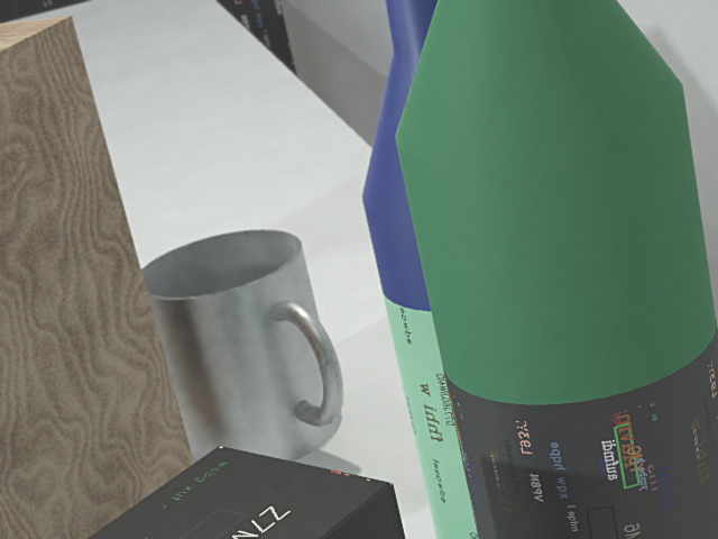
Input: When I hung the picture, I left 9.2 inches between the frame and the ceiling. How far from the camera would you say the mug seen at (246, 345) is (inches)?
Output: 32.2 inches
